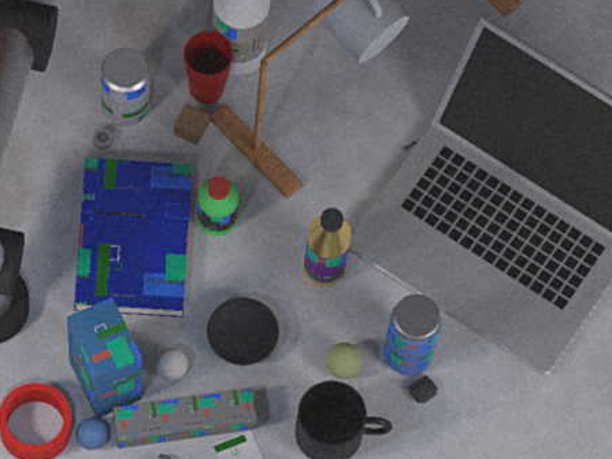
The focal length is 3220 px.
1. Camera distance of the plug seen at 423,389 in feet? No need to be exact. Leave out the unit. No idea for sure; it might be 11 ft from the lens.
14
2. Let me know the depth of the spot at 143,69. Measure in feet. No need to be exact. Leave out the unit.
14
